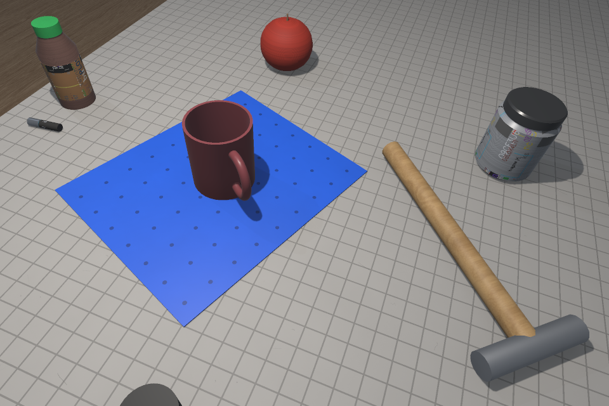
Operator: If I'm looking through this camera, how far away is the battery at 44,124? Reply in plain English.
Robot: 531mm, roughly.
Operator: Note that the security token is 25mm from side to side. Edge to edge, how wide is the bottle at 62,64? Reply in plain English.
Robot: Roughly 47mm.
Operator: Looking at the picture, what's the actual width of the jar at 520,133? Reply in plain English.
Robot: Something like 73mm.
